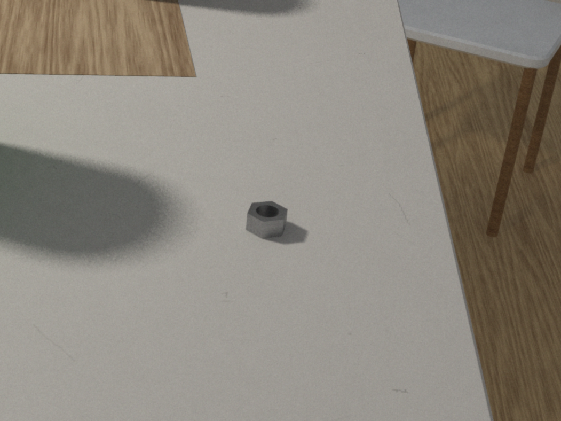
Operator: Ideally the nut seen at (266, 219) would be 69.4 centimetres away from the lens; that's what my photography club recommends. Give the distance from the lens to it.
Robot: Measured from the camera, the nut seen at (266, 219) is 51.1 centimetres away.
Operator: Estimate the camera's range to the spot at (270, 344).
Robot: The distance from the camera to the spot at (270, 344) is 44 centimetres.
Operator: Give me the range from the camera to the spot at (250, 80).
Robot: The spot at (250, 80) is at a depth of 68.6 centimetres.
